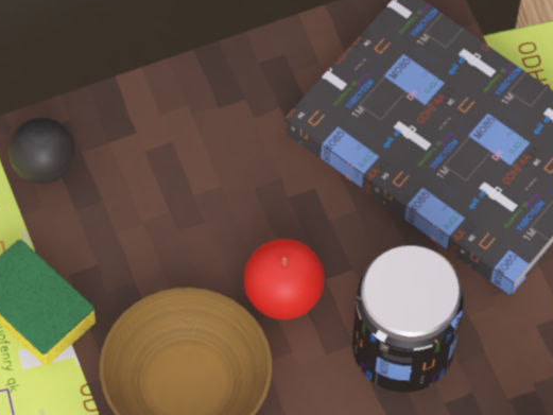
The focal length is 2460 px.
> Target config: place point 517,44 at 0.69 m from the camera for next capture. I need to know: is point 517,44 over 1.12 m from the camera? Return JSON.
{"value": true}
